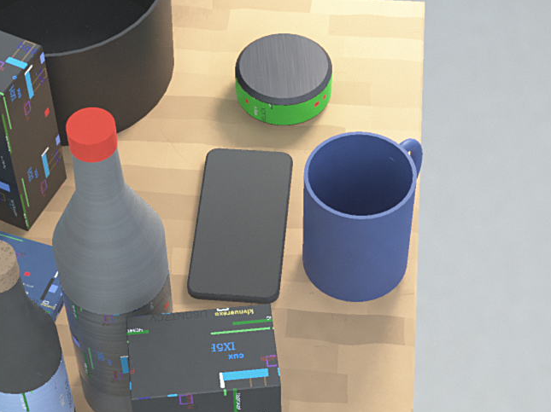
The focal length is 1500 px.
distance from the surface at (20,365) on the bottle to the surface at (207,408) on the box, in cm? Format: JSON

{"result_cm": 12.9}

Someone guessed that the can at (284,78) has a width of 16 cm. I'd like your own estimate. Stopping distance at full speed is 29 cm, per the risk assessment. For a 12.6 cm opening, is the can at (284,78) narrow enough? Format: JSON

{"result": true}

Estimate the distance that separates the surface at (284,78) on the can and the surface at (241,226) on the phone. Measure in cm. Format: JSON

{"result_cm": 14.6}

